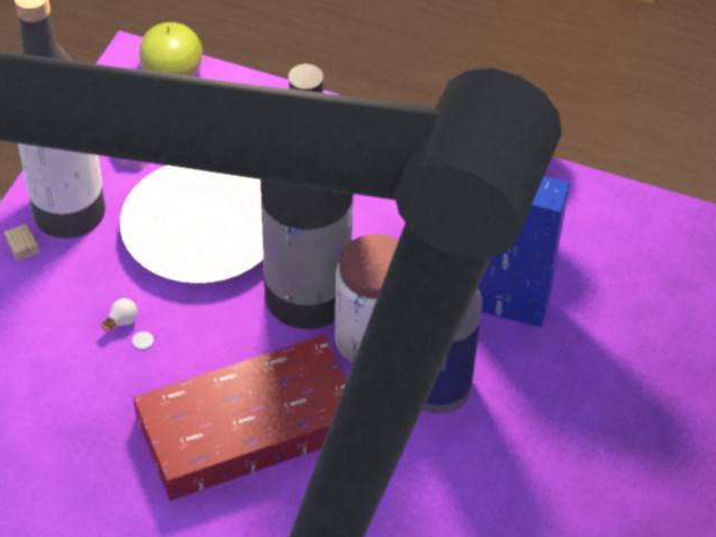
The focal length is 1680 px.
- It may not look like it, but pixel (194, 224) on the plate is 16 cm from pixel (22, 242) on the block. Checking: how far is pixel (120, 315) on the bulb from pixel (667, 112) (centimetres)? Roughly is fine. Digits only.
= 158
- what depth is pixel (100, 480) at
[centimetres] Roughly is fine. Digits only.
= 141
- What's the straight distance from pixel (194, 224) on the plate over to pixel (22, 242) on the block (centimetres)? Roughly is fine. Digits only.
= 16
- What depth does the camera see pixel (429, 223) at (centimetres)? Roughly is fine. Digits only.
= 76
